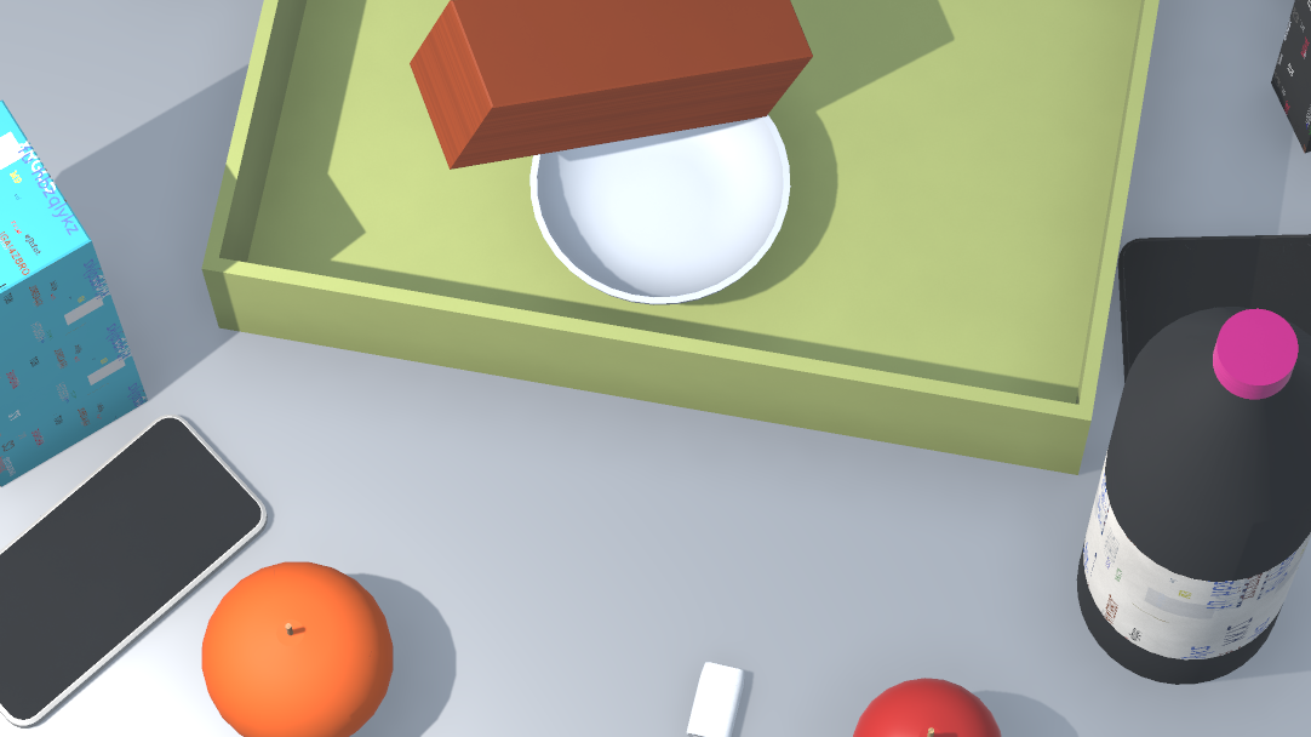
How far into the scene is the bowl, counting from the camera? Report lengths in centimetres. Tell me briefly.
Roughly 208 cm.
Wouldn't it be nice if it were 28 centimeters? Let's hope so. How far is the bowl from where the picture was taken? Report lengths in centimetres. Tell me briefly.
208 cm or so.
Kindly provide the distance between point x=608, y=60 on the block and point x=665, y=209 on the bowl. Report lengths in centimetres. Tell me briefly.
Estimated: 12 cm.
